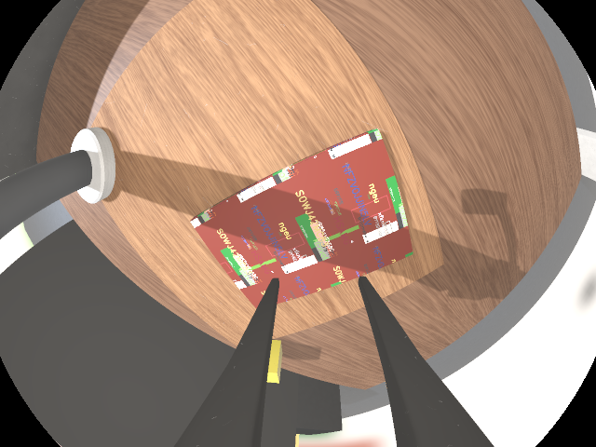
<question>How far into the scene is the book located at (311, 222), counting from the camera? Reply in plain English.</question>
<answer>The book located at (311, 222) is at a depth of 6.3 in.</answer>
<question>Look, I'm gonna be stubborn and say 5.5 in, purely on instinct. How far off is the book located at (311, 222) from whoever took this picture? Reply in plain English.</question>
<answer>The book located at (311, 222) is at a depth of 6.3 in.</answer>
